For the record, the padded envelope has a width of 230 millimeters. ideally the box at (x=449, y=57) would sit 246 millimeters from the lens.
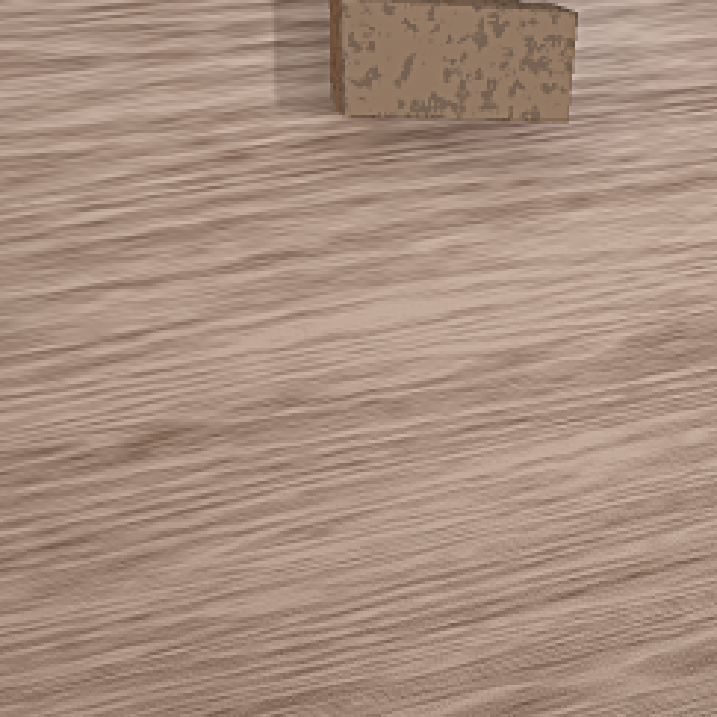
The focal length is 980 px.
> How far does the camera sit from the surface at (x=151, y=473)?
About 406 millimeters from the camera.
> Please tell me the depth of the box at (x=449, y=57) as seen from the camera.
Looks like 322 millimeters.
